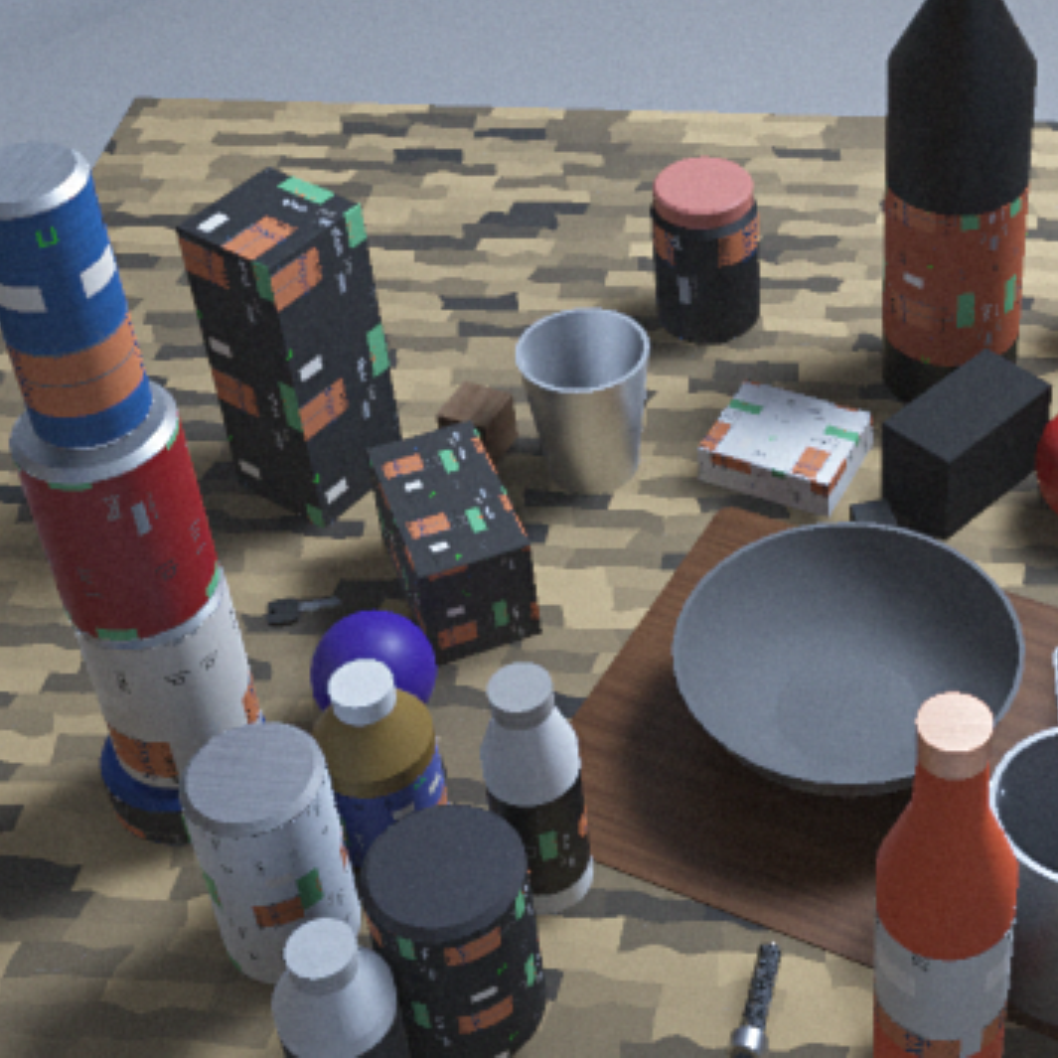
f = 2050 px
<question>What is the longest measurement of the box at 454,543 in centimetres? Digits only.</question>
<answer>12.9</answer>
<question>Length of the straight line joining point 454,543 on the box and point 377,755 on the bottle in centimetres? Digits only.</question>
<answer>16.8</answer>
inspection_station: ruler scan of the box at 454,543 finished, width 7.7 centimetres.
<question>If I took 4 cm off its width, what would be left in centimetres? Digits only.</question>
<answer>3.7</answer>
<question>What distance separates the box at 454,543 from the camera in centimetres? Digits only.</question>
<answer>112.4</answer>
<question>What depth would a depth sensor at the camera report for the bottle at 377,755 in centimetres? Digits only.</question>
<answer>98.1</answer>
